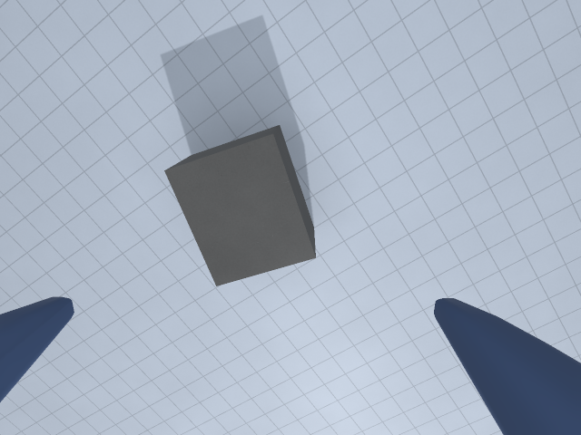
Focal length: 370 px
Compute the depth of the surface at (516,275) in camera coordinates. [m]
~0.23 m.

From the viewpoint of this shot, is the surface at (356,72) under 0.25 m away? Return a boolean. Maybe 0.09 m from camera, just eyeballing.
True

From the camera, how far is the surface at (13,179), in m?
~0.23 m.

